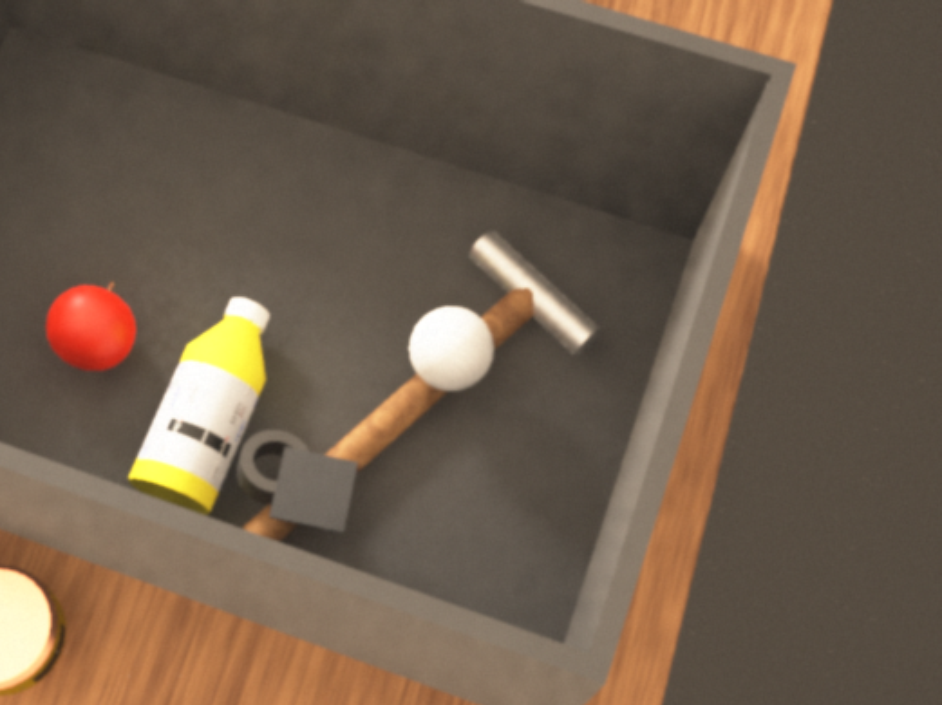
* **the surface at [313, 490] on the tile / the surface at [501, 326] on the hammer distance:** 19 centimeters
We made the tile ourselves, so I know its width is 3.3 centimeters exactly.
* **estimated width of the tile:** 3.3 centimeters
